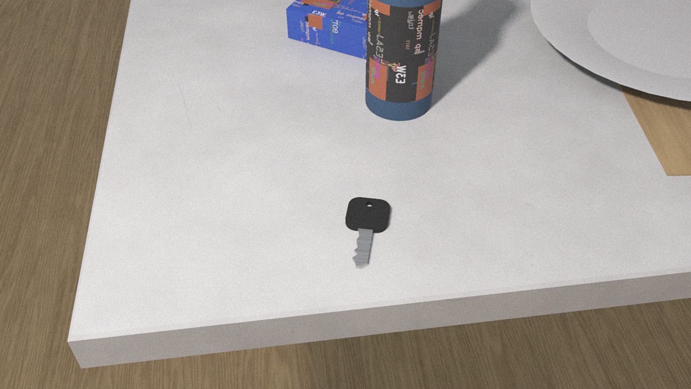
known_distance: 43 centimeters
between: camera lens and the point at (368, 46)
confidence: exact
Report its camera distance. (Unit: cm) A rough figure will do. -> 43
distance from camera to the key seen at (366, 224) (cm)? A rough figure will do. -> 38
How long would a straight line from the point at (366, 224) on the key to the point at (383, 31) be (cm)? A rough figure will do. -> 12
